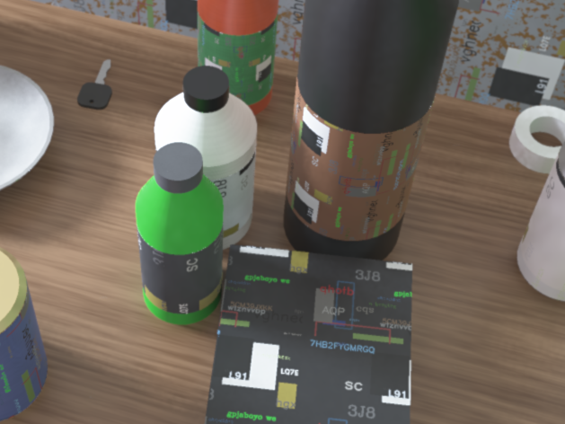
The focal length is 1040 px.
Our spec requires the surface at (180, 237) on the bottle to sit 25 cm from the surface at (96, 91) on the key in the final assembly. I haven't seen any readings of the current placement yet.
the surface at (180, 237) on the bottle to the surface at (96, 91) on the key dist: 25.1 cm
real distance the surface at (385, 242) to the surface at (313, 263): 5.8 cm
